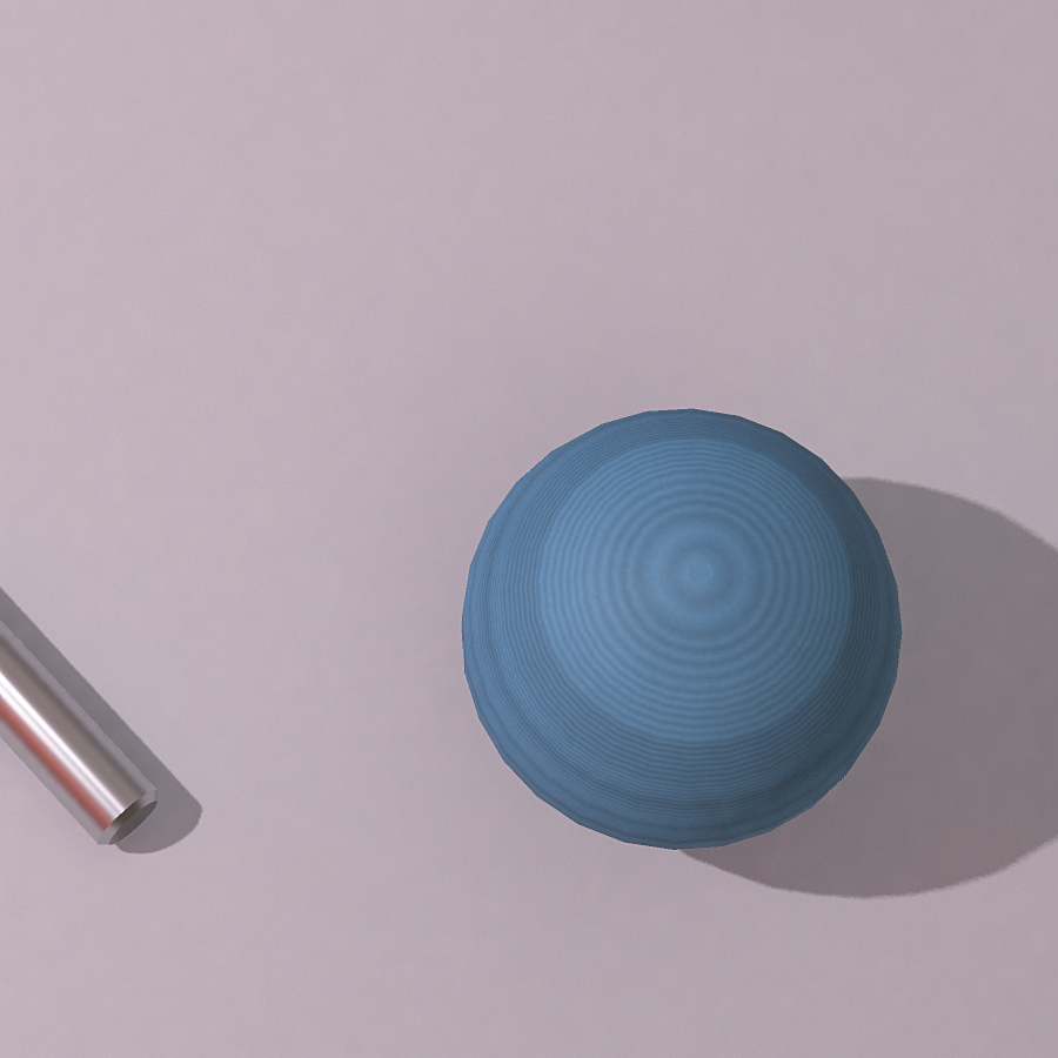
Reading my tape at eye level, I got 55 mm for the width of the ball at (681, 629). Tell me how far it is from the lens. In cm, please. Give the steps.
True size = 5.5 cm (as stated)
Edges: (499, 507), (861, 749)
Size in the image = √((861 − 499)² + (749 − 507)²) = 435 px
Focal length ≈ 3590 px
Distance = focal length × true size / size in the image = 3590 × 5.5 / 435 = 45.4 cm
